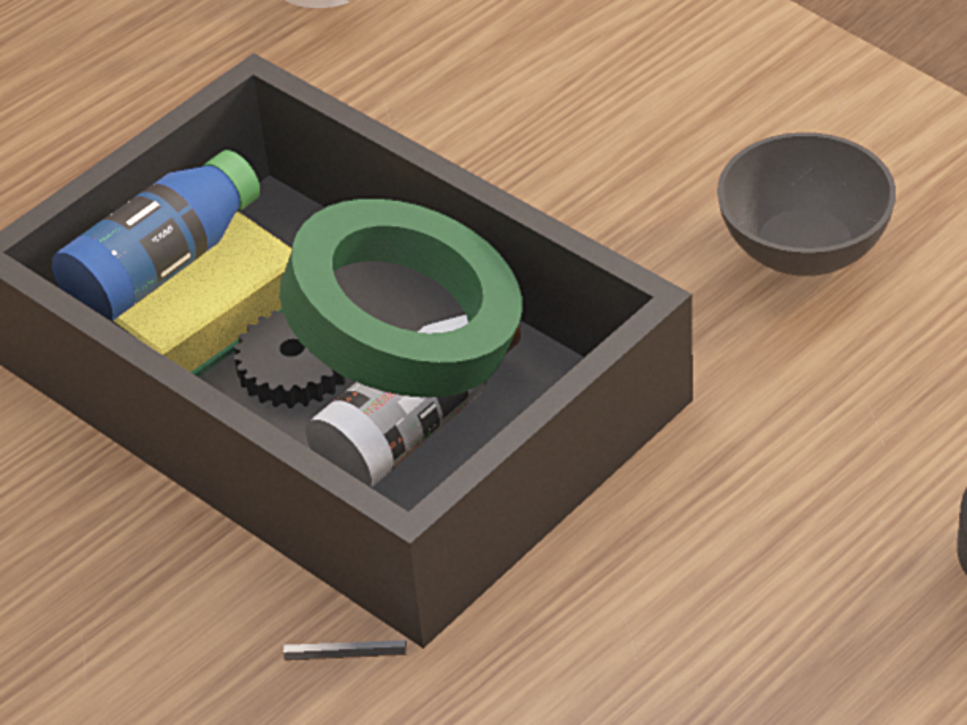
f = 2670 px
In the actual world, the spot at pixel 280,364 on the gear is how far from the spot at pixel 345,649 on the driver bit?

0.18 m.

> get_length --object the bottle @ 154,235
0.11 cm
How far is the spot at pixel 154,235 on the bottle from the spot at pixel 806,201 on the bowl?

0.35 m.

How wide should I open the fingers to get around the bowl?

0.09 m.

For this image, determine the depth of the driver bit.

1.23 m.

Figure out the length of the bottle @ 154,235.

That 0.11 cm doesn't fit this picture. I'd estimate 0.11 m.

